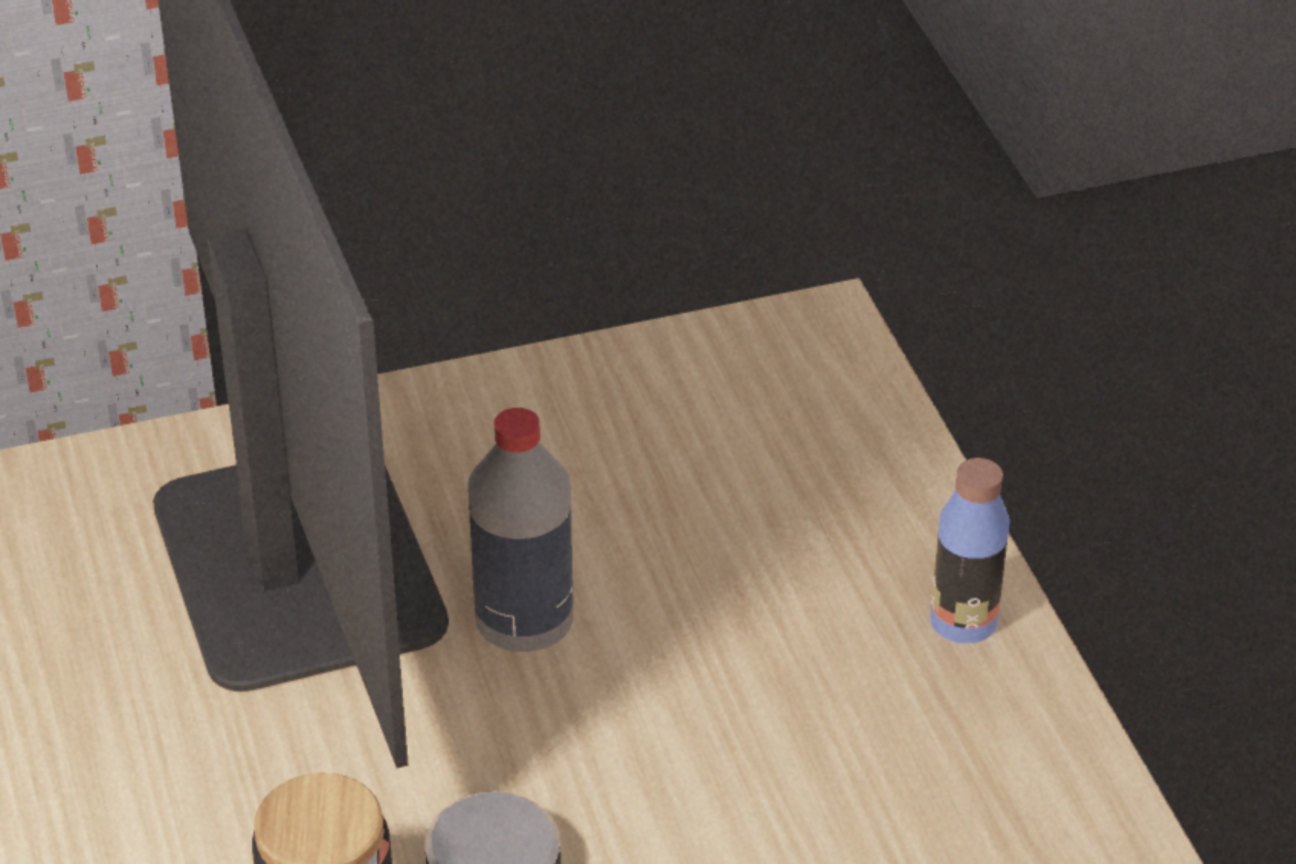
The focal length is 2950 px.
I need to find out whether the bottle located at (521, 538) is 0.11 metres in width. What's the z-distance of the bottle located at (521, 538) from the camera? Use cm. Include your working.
True span ≈ 6.7 cm
Opposite edges: (470, 531), (571, 528)
Span in the image = √((571 − 470)² + (531 − 528)²) = 101 px
Distance = focal length × true span ÷ span in the image = 2950 × 6.7 ÷ 101 = 195.7 cm
